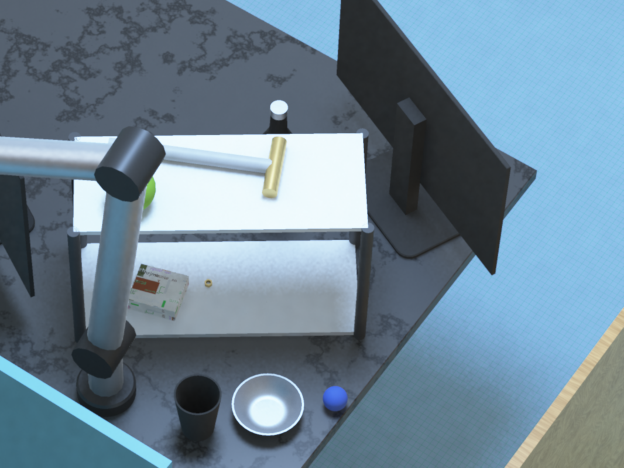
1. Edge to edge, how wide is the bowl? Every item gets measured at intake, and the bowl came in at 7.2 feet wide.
That 7.2 feet doesn't fit this picture. I'd estimate 0.4 feet.
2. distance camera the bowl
Approx. 16.4 feet.
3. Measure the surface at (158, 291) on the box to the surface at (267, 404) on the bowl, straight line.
Approx. 0.9 feet.
